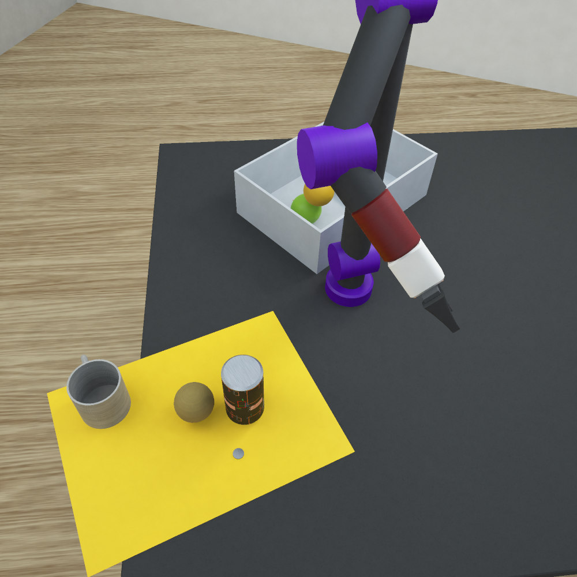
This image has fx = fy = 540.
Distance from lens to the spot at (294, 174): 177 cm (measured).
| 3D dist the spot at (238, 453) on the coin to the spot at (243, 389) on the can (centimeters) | 17.3 |
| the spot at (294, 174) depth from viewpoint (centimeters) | 177 |
